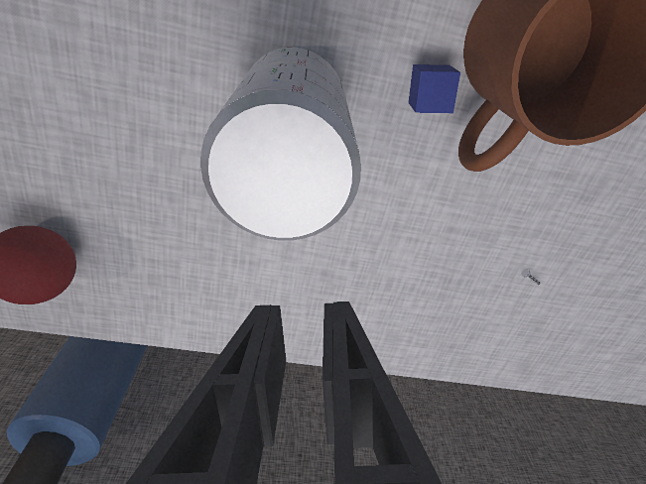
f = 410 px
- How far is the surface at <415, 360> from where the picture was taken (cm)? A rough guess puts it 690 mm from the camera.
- 40.6 centimetres.
